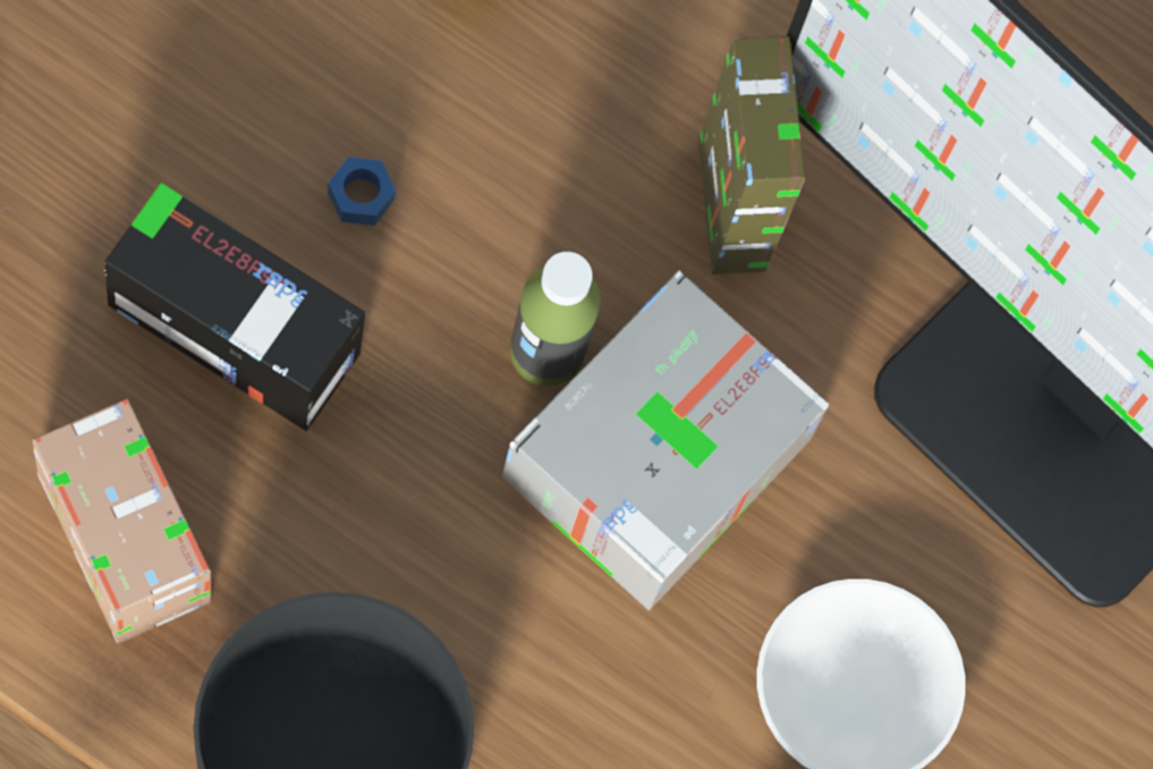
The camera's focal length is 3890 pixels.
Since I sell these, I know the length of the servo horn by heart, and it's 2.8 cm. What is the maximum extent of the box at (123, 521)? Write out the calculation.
Distance ≈ 242.0 cm
Edges: (76, 421), (169, 619)
Size in pixels = √((169 − 76)² + (619 − 421)²) = 219 px
Real size = distance × size in pixels / focal length = 242.0 × 219 / 3890 = 13.6 cm
